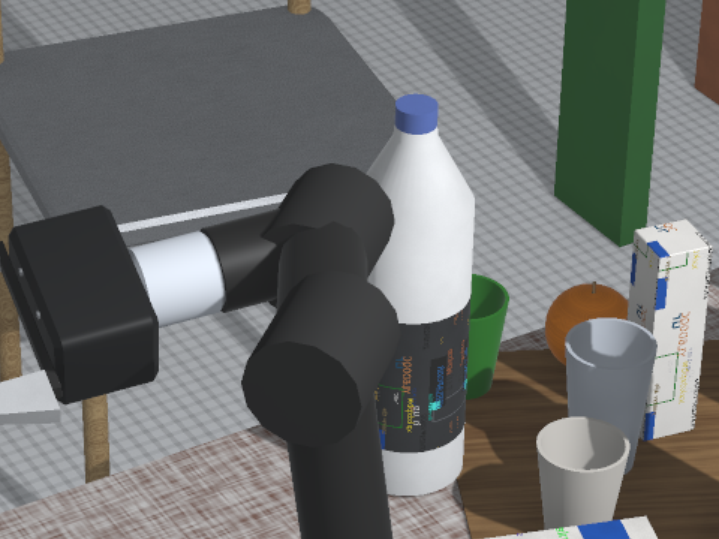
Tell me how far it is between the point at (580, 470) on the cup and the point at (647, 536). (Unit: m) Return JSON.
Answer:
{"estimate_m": 0.07}
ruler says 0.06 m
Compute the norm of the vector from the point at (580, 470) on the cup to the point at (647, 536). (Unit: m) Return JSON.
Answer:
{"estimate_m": 0.06}
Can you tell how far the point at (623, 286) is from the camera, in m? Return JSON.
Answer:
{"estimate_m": 3.37}
